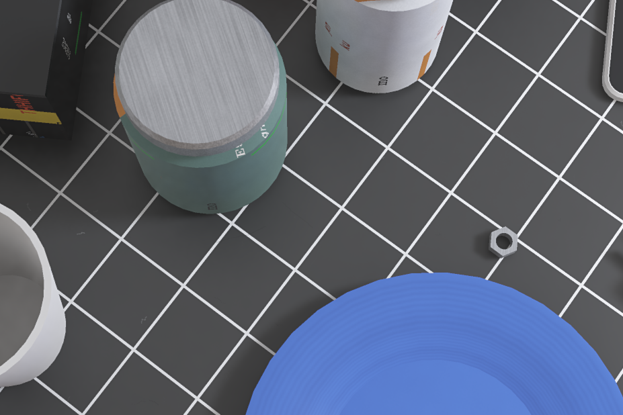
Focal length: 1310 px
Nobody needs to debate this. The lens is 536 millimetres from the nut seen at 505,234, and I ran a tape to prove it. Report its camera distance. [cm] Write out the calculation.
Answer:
Distance from the camera = 53.6 cm (from the question)
Answer: 53.6 cm
